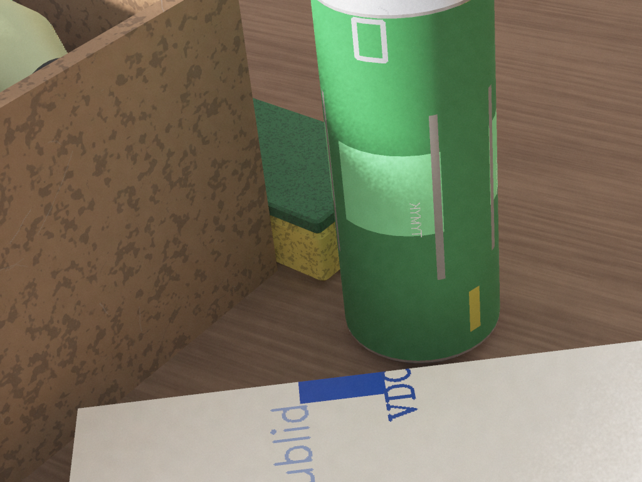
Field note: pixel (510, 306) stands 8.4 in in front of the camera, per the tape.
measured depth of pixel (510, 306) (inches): 8.4
